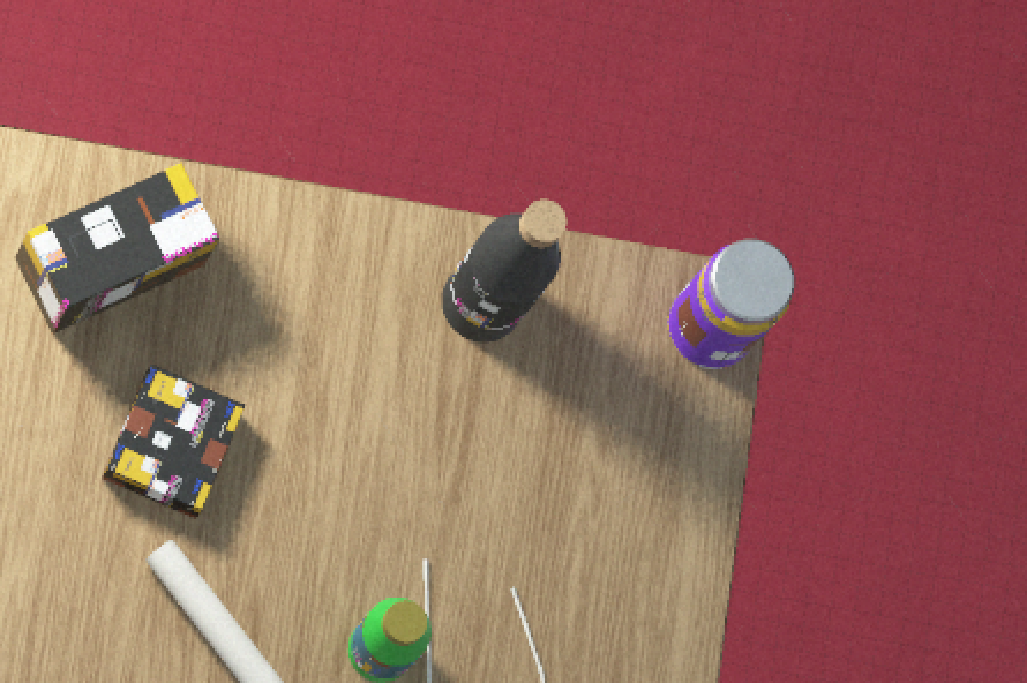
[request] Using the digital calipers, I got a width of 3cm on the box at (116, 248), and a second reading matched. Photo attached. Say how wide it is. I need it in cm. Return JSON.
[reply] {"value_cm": 3}
